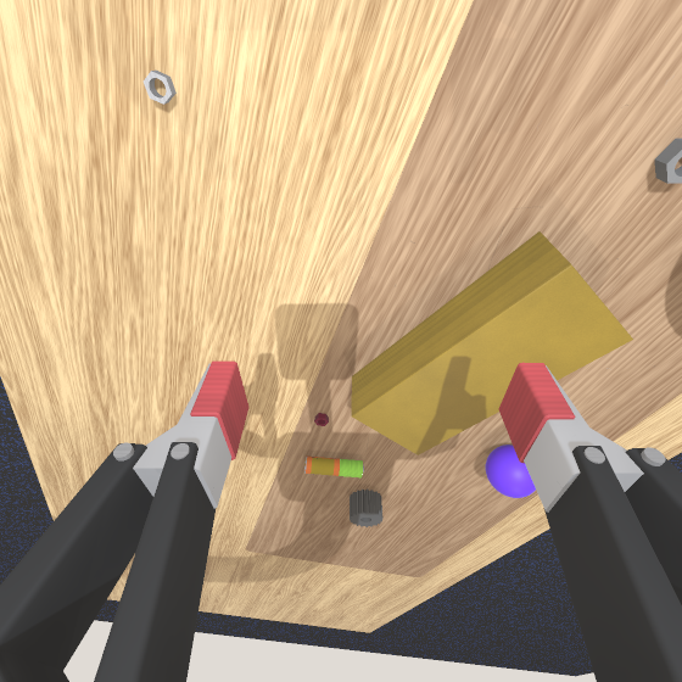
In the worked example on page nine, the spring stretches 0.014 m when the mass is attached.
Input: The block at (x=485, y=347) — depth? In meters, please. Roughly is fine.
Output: 0.19 m
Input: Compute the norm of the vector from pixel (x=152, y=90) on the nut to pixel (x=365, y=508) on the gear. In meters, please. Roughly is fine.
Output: 0.34 m
